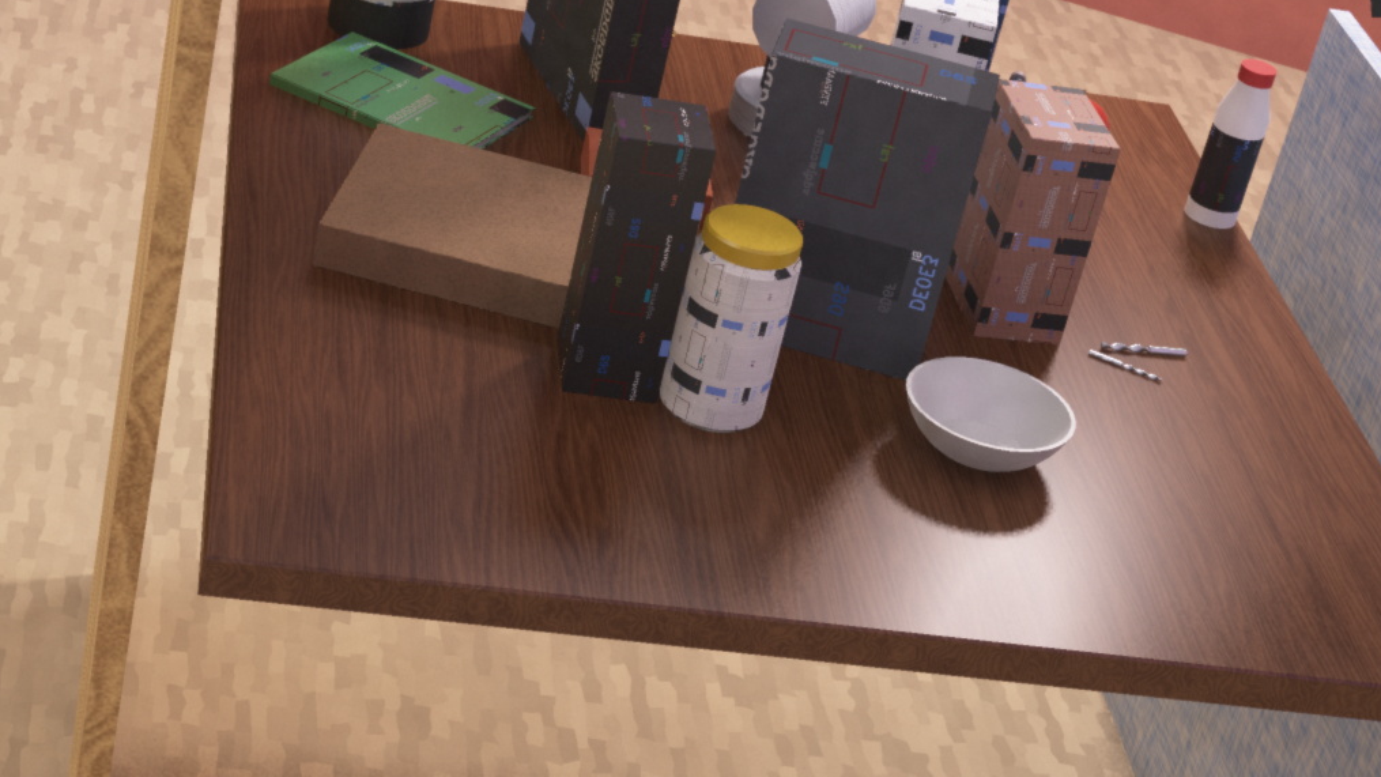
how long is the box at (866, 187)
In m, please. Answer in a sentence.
The span of the box at (866, 187) along its longest direction is 0.23 m.
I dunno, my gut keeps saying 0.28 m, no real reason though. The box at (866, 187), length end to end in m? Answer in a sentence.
The span of the box at (866, 187) along its longest direction is 0.23 m.
